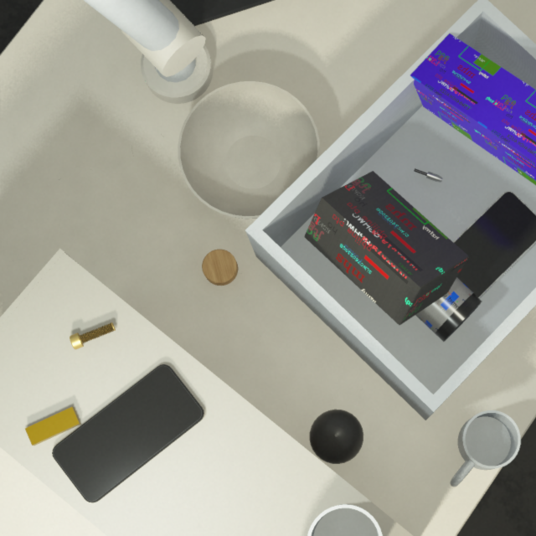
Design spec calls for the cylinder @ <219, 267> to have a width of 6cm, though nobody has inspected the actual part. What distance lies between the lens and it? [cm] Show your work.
Physical span ≈ 4.4 cm
Endpoints: (202, 267), (237, 267)
Span in the image = 237 − 202 = 35 px
Focal length ≈ 1320 px
Depth = focal length × physical span ÷ span in the image = 1320 × 4.4 ÷ 35 = 165.9 cm
